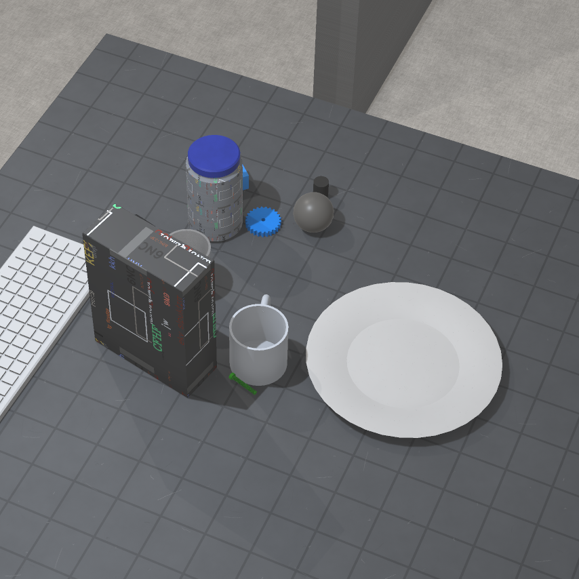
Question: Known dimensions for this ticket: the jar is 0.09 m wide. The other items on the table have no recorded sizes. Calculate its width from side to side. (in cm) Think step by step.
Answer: True size ≈ 9.0 cm (your figure)
Answer: 9.0 cm
